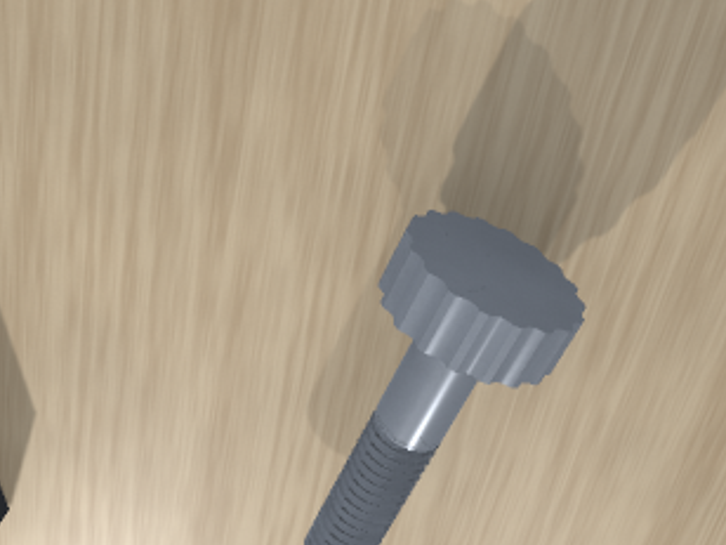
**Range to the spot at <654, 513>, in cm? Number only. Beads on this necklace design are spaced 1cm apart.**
28.6

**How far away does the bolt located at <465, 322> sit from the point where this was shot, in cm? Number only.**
21

